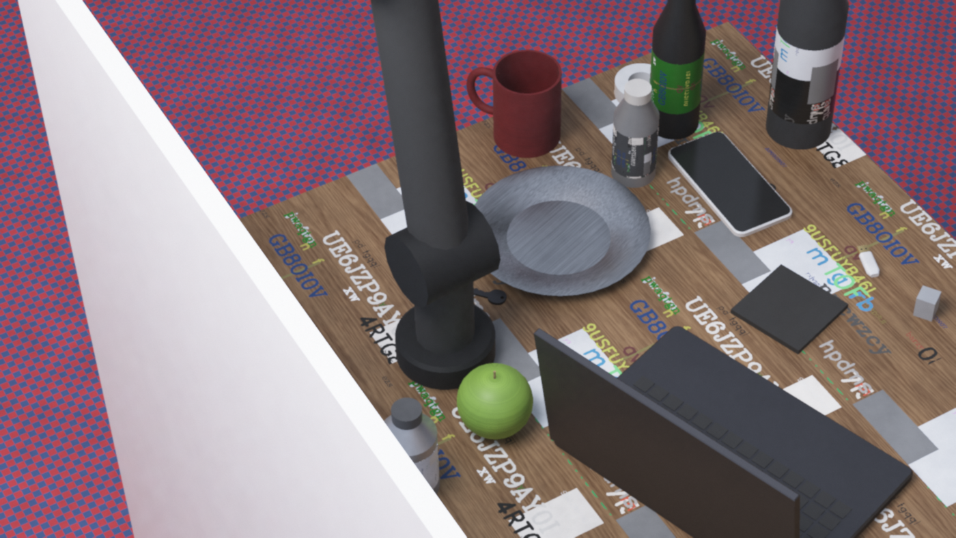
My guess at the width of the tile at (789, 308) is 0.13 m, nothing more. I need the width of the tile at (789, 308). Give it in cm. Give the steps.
Depth ≈ 229.3 cm
Opposite edges: (755, 287), (823, 329)
Size in pixels = sqrt((823 - 755)^2 + (329 - 287)^2) = 80 px
Focal length ≈ 2140 px
Actual size = depth * size in pixels / focal length = 229.3 * 80 / 2140 = 8.6 cm
